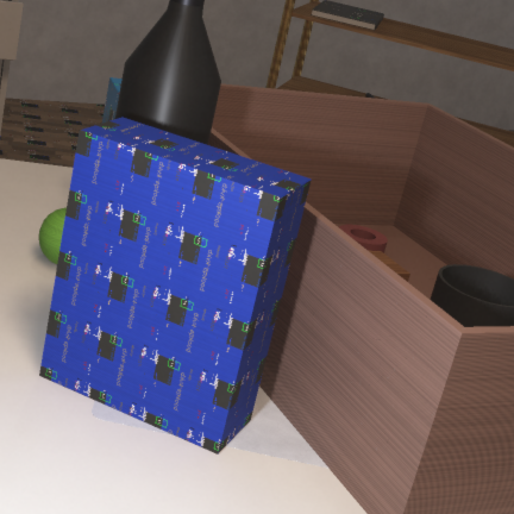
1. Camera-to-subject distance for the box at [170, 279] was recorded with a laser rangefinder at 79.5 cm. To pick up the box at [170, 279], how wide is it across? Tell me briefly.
17.6 cm wide.
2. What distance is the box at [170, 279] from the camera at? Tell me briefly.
The answer is 79.5 cm.
